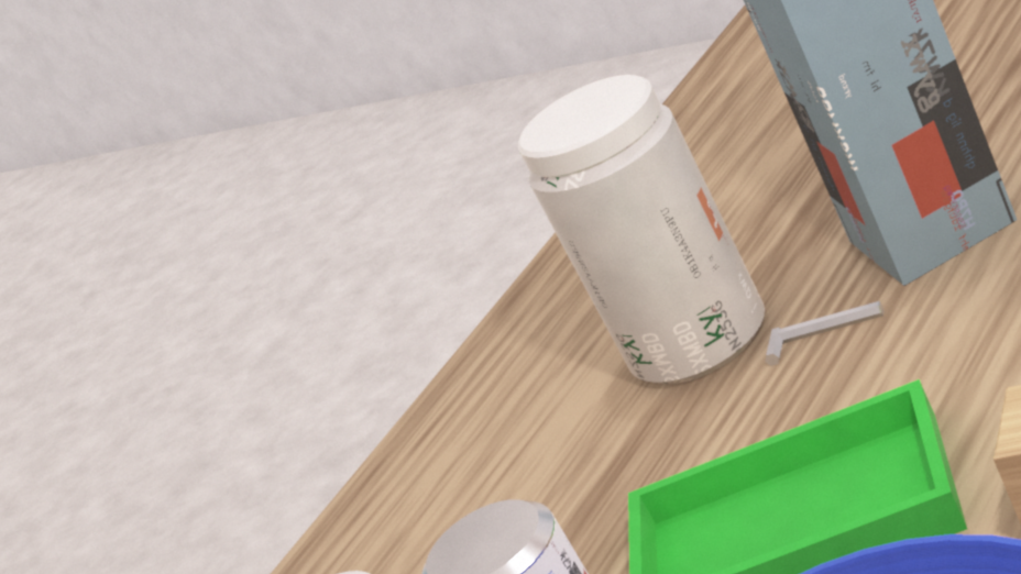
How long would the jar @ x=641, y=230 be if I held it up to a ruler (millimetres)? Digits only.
159
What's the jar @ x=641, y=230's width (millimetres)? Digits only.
78
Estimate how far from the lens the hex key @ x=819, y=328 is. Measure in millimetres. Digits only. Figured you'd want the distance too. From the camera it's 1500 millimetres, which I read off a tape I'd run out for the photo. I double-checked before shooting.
1500
